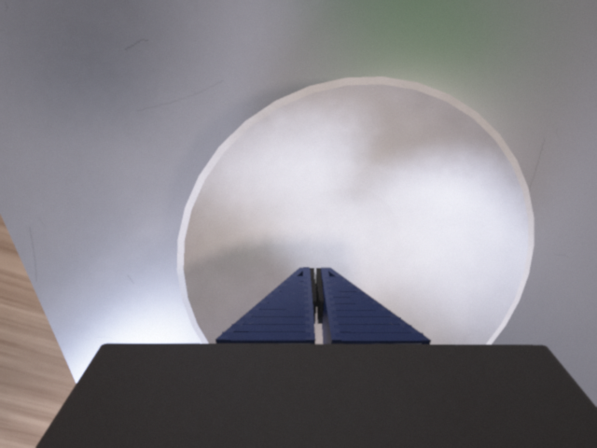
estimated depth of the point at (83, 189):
17.7 cm
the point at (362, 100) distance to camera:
14.5 cm
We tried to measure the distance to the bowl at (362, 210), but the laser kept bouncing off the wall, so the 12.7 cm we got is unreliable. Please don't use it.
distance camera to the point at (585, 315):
22.7 cm
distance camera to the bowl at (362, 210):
18.8 cm
